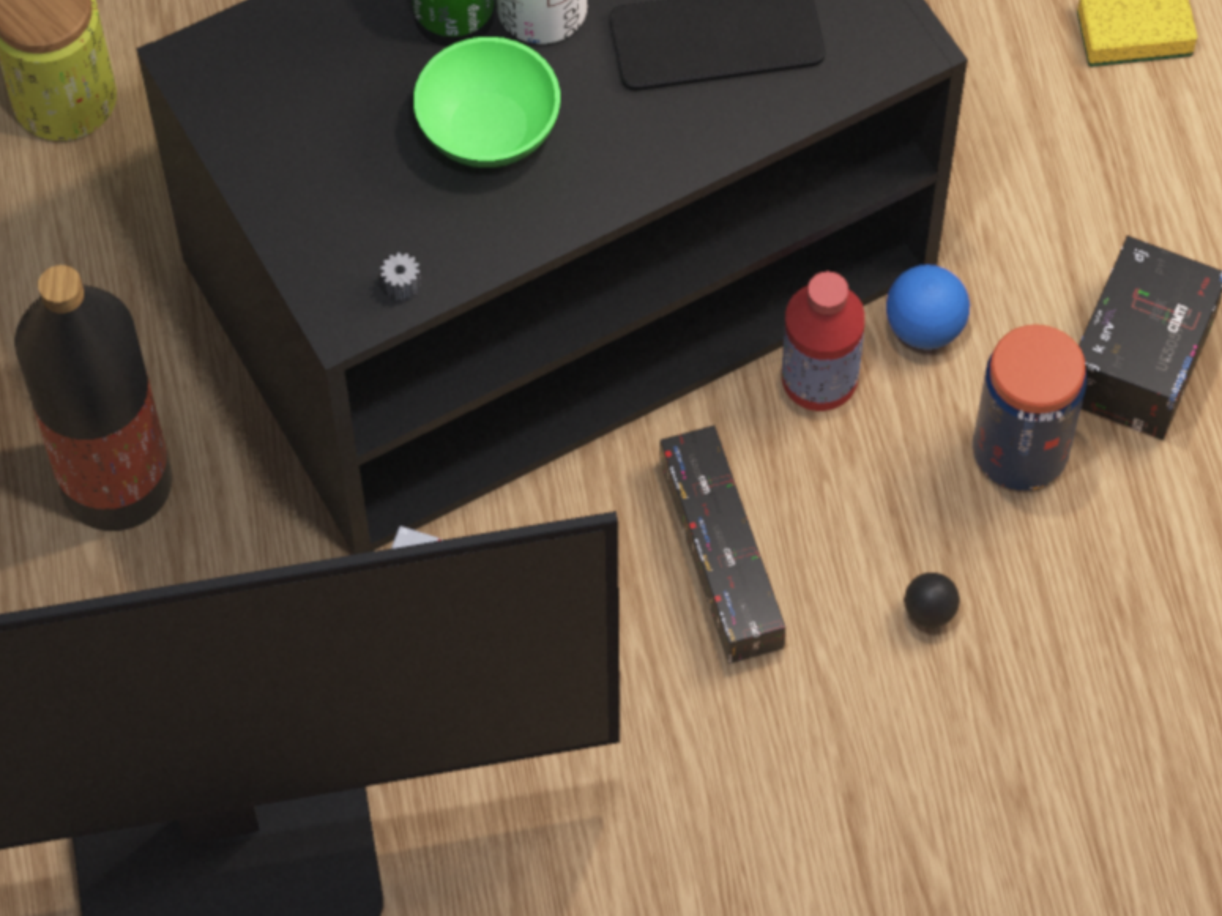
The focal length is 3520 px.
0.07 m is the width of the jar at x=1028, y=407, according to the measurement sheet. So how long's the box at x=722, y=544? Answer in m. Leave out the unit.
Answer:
0.18
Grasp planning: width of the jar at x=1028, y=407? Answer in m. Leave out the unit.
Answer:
0.07
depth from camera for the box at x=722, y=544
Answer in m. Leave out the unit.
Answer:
2.52
